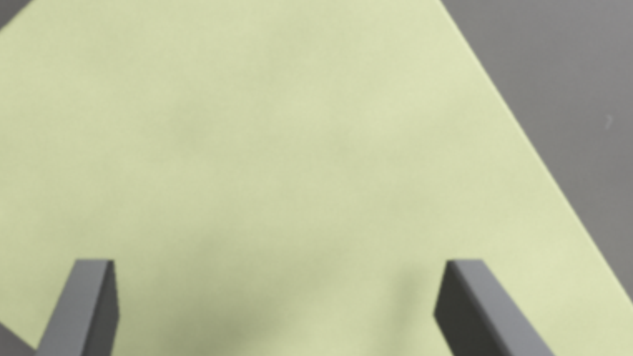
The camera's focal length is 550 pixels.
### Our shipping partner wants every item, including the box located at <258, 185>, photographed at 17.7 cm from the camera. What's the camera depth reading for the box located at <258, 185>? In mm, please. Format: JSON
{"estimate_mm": 157}

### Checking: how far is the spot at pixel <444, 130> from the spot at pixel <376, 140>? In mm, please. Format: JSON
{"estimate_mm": 19}

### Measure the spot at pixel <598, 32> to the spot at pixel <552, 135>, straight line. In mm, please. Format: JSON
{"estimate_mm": 35}

